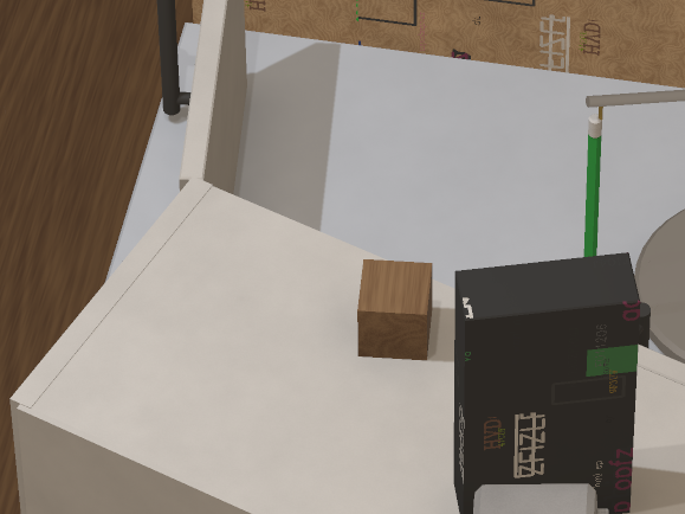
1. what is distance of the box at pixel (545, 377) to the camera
2.49 m
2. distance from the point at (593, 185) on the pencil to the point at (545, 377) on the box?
0.31 m
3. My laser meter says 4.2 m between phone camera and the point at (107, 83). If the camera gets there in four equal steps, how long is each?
1.05 m
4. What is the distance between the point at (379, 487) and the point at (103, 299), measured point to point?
0.2 m
